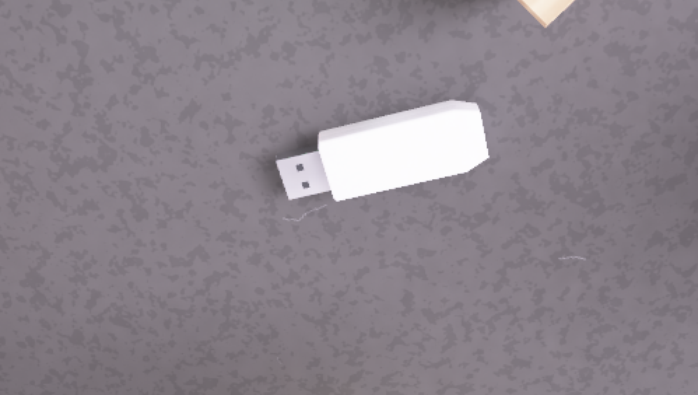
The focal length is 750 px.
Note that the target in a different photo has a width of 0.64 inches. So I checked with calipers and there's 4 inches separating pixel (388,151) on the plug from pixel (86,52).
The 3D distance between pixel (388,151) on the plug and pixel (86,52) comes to 4 inches.
